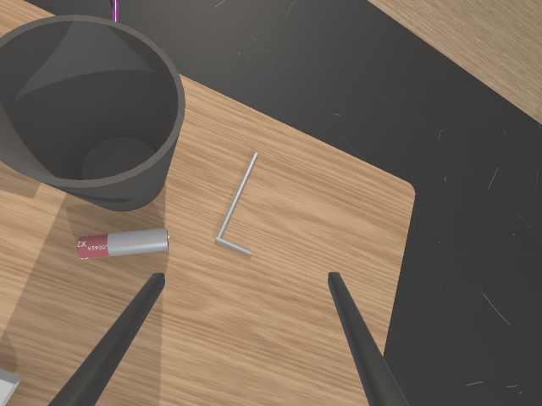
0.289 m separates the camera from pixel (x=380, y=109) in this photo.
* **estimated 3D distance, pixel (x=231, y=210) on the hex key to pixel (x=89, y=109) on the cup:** 0.105 m
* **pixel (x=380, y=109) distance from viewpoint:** 0.289 m
